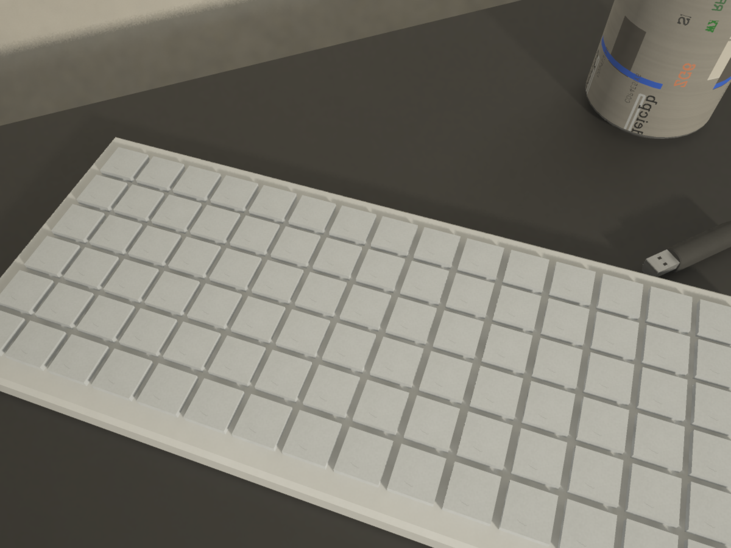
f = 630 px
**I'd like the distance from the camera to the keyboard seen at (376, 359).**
9.3 in

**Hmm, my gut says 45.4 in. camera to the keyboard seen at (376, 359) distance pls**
9.3 in

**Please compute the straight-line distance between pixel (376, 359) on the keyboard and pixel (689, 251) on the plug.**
5.7 in

